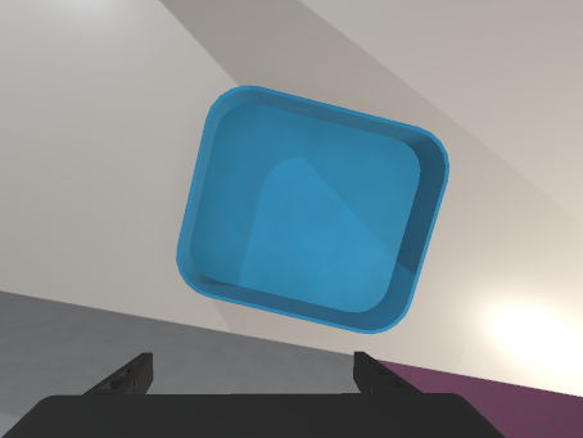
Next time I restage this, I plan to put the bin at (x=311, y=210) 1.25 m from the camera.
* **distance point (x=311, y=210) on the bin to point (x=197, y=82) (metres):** 0.19
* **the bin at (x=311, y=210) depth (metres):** 0.38
